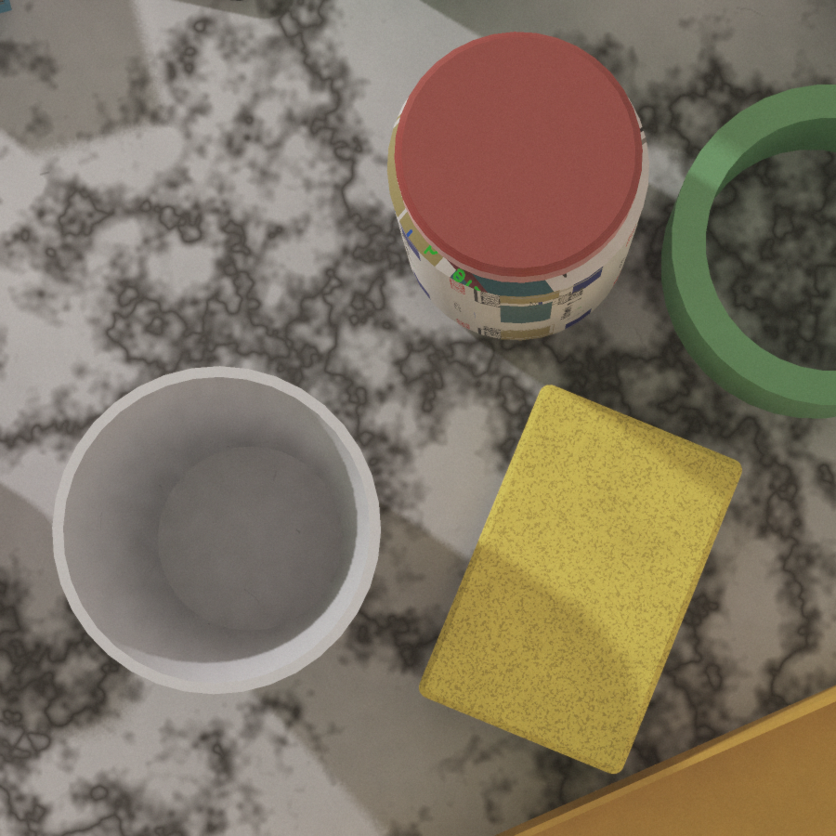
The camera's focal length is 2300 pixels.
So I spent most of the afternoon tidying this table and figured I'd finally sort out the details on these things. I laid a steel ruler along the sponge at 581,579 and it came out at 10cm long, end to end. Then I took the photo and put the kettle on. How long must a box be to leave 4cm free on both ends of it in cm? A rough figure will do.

18cm.

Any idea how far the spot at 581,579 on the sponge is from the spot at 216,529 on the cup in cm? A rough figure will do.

12cm.

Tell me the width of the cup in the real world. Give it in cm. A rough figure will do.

9cm.

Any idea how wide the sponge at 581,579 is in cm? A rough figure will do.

7cm.

